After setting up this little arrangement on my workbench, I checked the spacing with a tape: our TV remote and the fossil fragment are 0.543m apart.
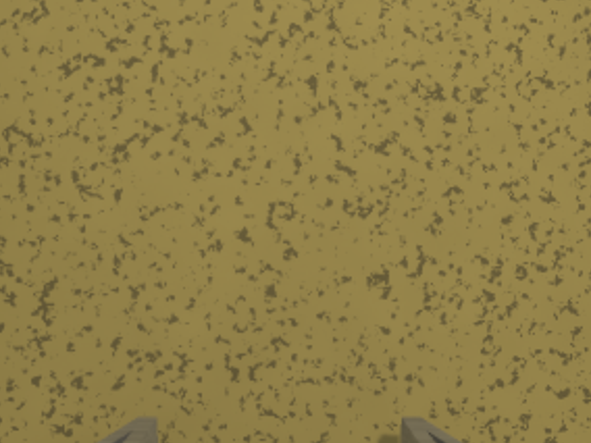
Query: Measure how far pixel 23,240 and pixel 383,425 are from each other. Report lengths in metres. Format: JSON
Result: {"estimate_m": 0.079}
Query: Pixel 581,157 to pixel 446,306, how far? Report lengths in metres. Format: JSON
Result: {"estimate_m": 0.041}
